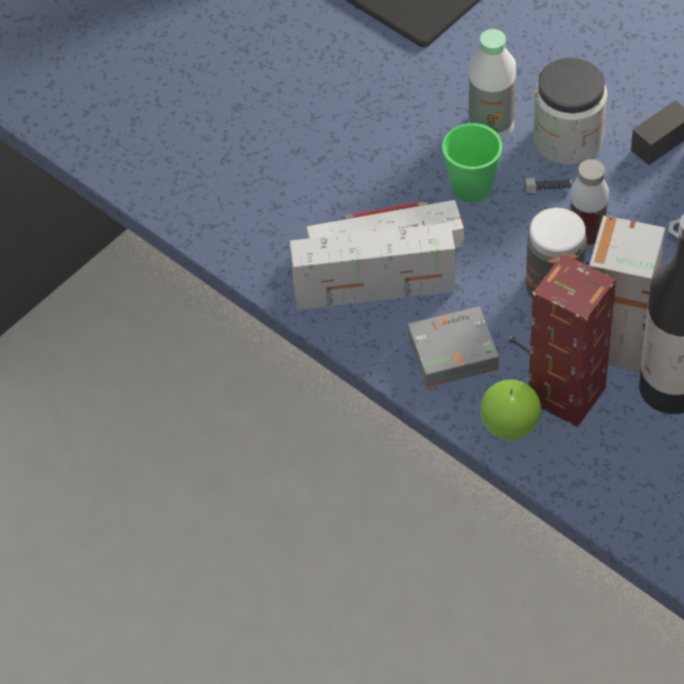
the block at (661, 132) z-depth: 2.79 m
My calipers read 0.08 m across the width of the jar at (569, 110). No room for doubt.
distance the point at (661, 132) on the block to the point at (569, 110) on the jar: 0.12 m
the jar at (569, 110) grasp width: 0.08 m
